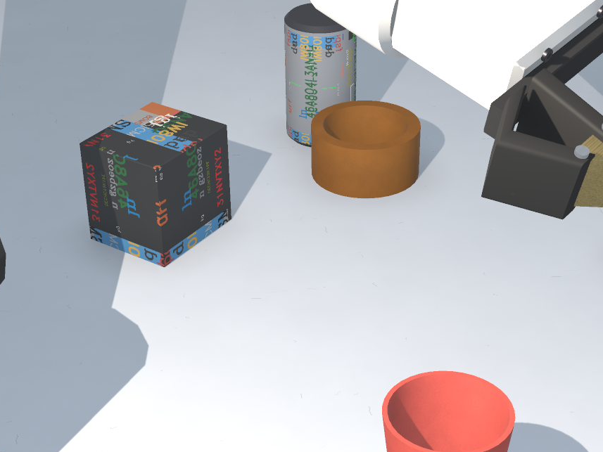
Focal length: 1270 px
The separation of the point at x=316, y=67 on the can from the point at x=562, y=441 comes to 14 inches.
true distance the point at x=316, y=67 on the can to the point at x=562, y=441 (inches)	14
